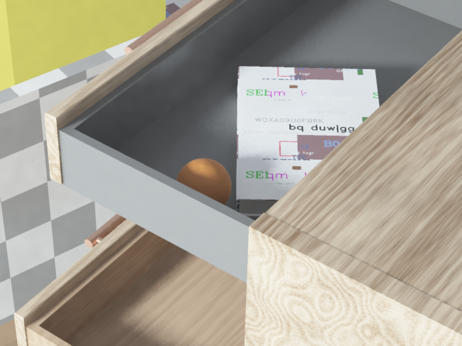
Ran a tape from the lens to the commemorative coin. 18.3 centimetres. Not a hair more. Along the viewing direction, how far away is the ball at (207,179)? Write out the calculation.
Real size: about 3.8 cm
Edges: (185, 165), (230, 188)
Size in pixels = sqrt((230 - 185)^2 + (188 - 165)^2) = 51 px
Focal length: about 1320 px
Distance from the camera = focal length * real size / size in pixels = 1320 * 3.8 / 51 = 98.4 cm
